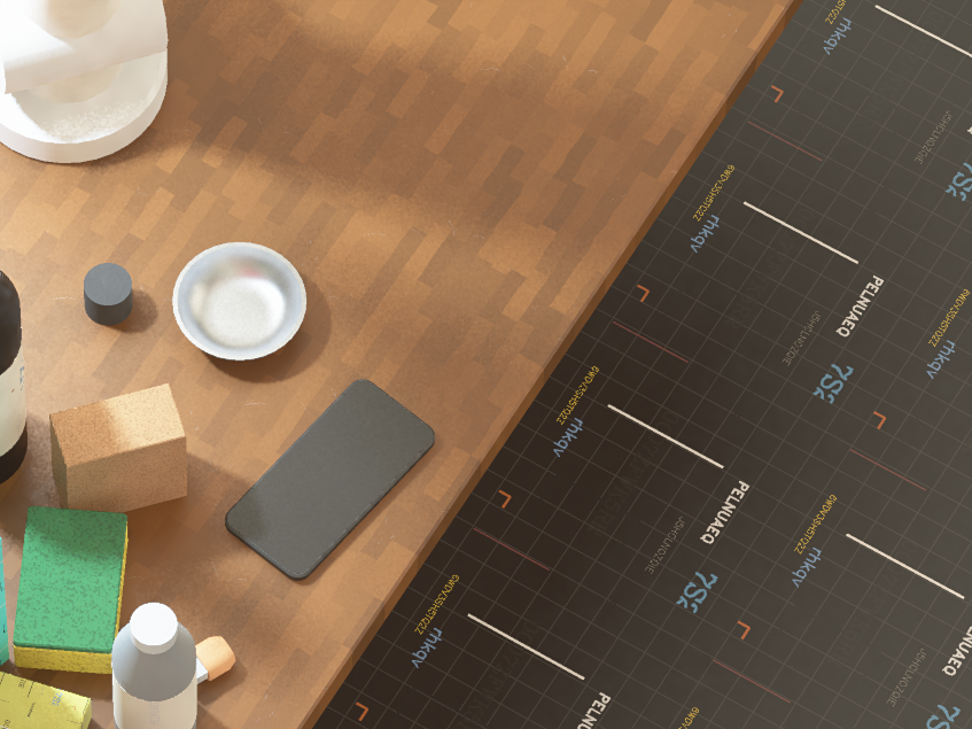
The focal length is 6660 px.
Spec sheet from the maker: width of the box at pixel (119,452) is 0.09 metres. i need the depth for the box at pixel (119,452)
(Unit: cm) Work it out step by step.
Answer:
Physical span ≈ 9.0 cm (given)
Endpoints: (52, 472), (185, 437)
Span in pixels = √((185 − 52)² + (472 − 437)²) = 138 px
Distance = focal length × physical span ÷ span in pixels = 6660 × 9.0 ÷ 138 = 434.3 cm
